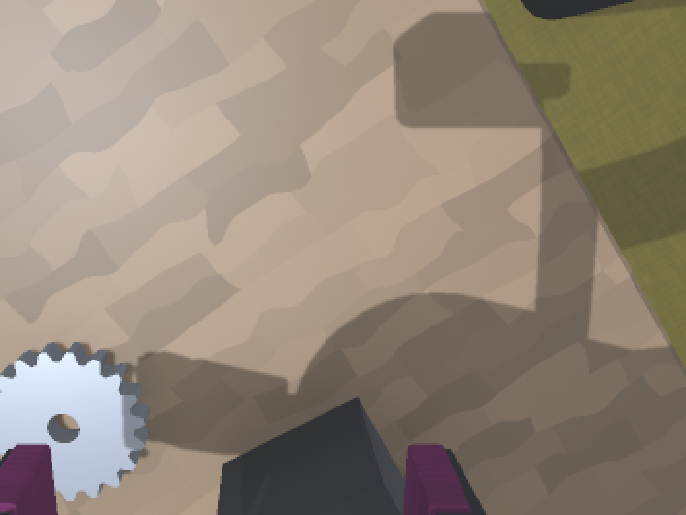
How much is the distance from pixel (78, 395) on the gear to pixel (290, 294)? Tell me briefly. That's roughly 7.3 centimetres.
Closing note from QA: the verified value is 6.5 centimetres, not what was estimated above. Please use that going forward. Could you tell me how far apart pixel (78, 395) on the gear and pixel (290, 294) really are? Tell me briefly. No need to estimate: it's 6.5 centimetres.
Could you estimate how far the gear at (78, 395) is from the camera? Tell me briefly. Depth: 18 centimetres.
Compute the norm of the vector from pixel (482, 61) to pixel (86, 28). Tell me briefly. 10.1 centimetres
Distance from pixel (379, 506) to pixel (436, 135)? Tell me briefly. Straight line: 9.4 centimetres.
